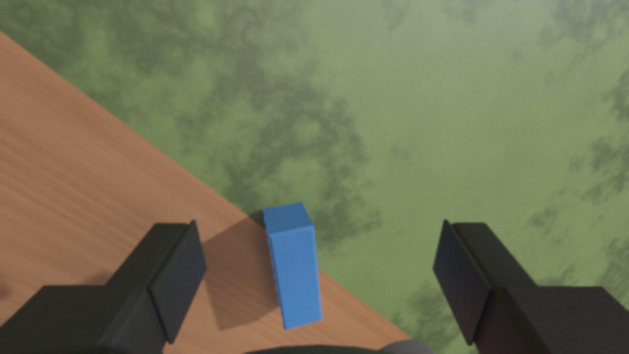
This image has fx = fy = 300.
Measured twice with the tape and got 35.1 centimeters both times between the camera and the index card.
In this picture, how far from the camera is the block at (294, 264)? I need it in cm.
17.8 centimeters
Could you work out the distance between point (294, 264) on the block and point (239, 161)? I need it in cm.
7 centimeters
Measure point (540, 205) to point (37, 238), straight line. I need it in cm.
36.9 centimeters
